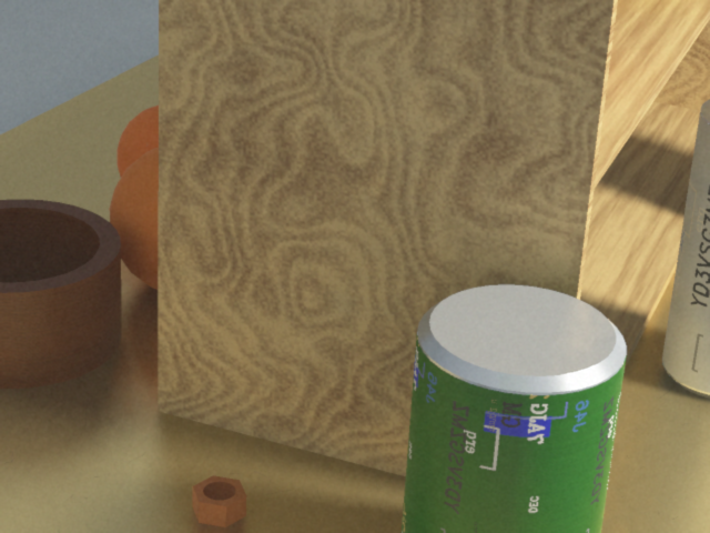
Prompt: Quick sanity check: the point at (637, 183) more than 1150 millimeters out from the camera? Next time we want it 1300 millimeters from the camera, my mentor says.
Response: Nope

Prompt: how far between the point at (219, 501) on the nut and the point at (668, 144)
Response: 463 millimeters

